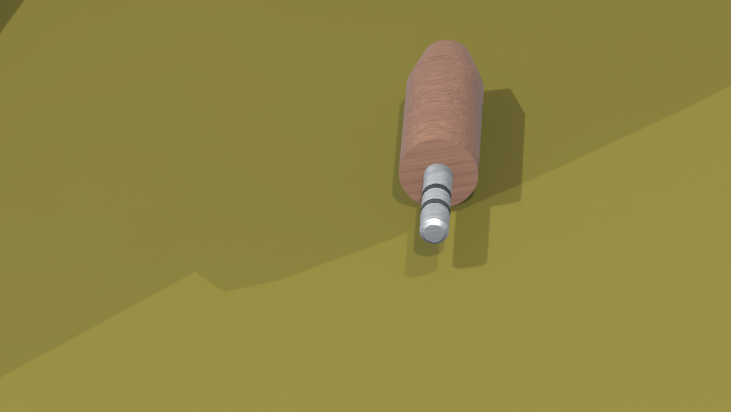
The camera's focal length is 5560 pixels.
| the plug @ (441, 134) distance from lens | 67.1 cm |
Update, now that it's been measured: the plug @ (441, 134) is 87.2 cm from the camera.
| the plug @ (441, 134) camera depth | 87.2 cm |
